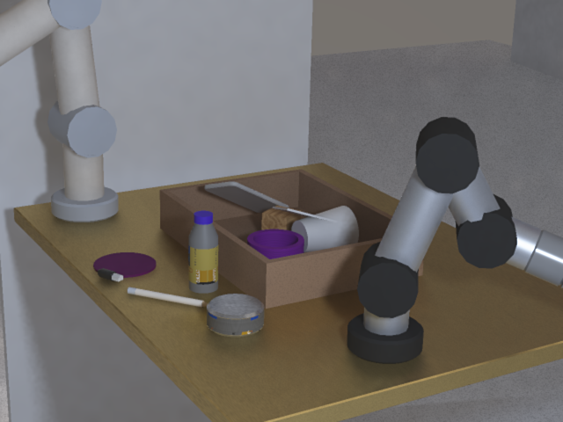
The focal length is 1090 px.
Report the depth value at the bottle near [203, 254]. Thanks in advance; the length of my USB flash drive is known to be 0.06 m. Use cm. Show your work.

Actual size ≈ 13.2 cm
Edge pixels: (203, 211), (203, 293)
Apparent size = 293 - 211 = 82 px
Depth = focal length * actual size / apparent size = 1090 * 13.2 / 82 = 175.5 cm
